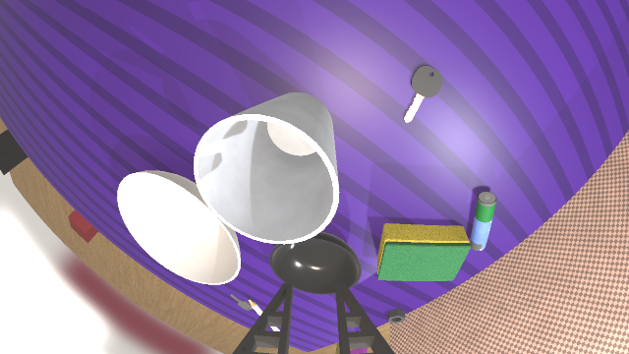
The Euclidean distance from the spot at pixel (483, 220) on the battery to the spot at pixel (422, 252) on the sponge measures 7.3 centimeters.
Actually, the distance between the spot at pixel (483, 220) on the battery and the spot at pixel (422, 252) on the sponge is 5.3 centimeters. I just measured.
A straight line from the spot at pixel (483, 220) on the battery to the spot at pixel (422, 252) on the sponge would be 5.3 centimeters long.
